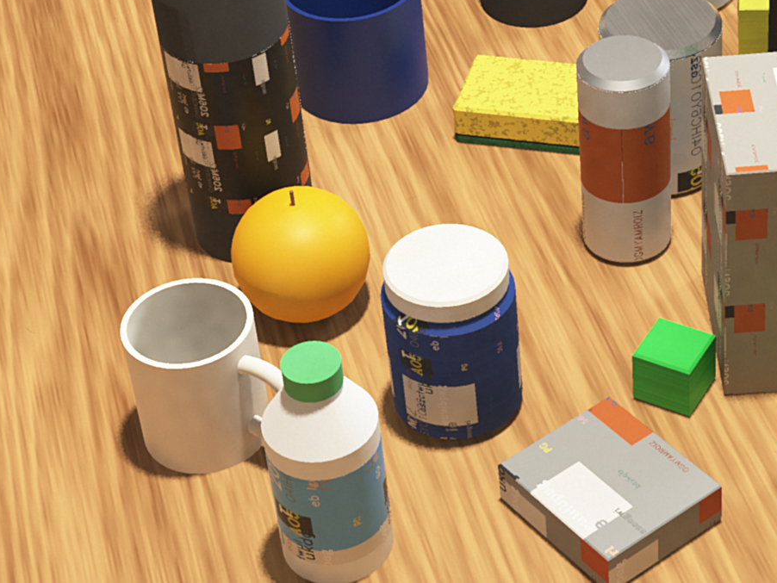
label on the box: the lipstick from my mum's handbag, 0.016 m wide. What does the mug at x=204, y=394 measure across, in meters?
0.074 m.
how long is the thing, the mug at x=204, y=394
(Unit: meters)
0.105 m.
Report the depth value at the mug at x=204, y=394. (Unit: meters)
1.15 m.
